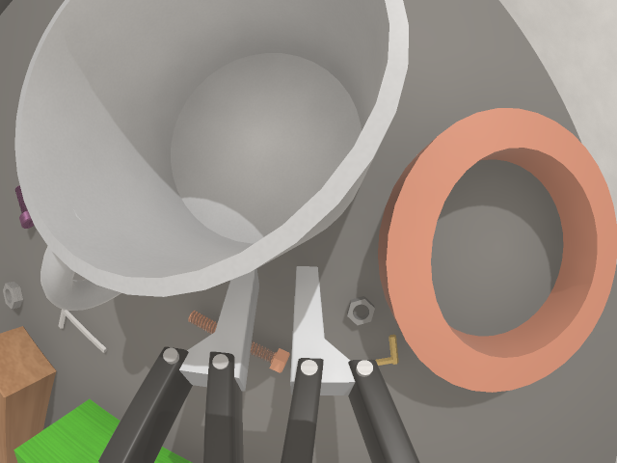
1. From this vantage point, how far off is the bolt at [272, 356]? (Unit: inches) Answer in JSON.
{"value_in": 4.7}
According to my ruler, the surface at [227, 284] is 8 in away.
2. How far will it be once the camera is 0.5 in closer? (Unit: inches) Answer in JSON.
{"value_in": 7.5}
